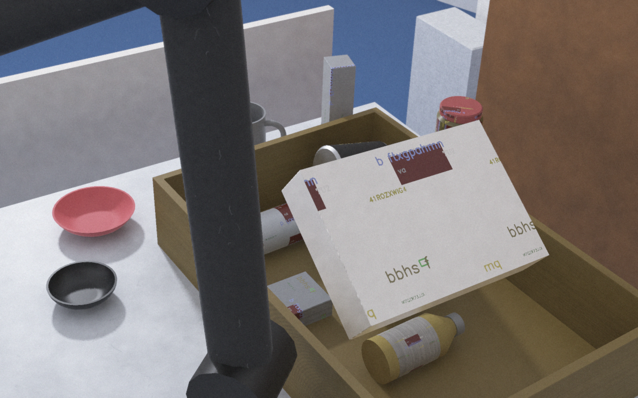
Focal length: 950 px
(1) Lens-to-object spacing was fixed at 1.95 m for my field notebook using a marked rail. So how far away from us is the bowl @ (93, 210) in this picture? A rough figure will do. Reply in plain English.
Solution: About 1.49 m from the camera.
